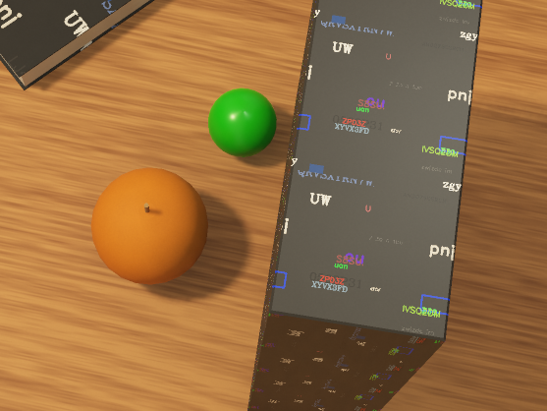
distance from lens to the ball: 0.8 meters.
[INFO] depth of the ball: 0.8 meters
